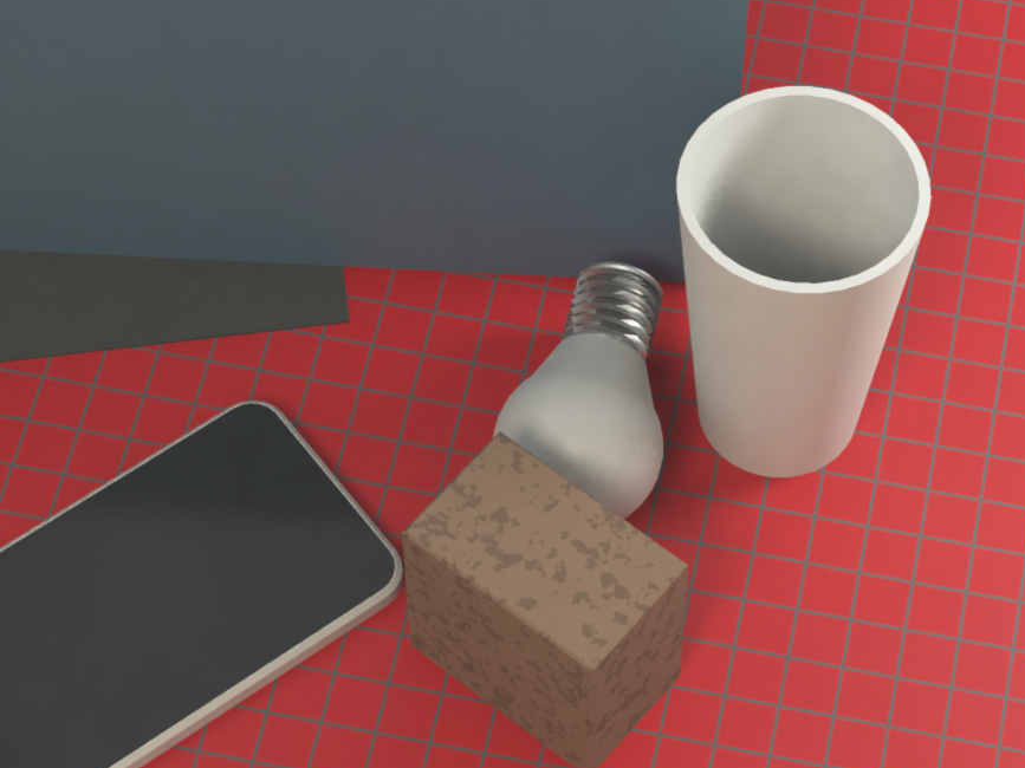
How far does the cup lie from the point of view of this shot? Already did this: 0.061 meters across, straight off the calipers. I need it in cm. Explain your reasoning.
Physical size = 6.1 cm (as stated)
Opposite edges: (682, 243), (893, 315)
Apparent size = √((893 − 682)² + (315 − 243)²) = 223 px
Focal length ≈ 3120 px
Distance = focal length × physical size ÷ apparent size = 3120 × 6.1 ÷ 223 = 85.3 cm
